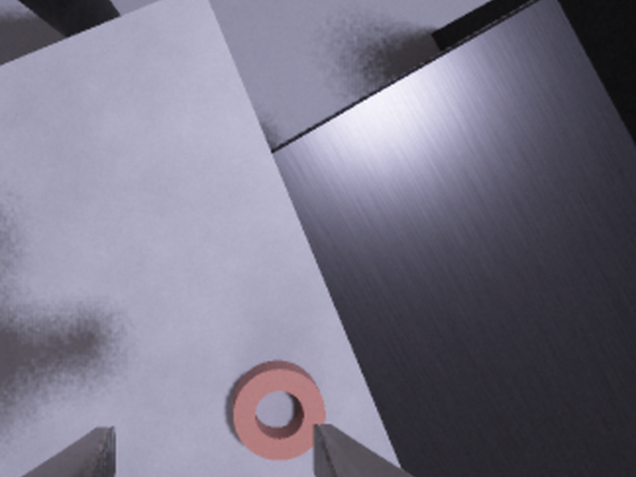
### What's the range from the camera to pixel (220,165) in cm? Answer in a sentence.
Pixel (220,165) sits about 43.9 cm away.

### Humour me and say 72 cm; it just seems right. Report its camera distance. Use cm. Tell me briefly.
Depth: 43.9 cm.

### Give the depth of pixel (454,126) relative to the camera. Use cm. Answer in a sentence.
The depth is 46.1 cm.

